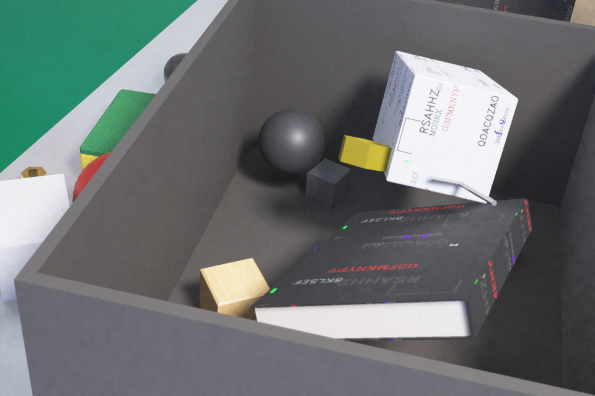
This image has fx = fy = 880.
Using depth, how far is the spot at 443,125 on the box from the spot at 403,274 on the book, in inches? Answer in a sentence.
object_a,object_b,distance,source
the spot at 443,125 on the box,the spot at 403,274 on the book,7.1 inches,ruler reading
It's 7.1 inches, as stated.
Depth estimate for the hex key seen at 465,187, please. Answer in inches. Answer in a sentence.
It's 29.9 inches away.
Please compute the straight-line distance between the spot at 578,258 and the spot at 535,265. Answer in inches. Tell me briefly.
3.7 inches
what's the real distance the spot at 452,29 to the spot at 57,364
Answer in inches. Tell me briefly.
Straight line: 22.2 inches.
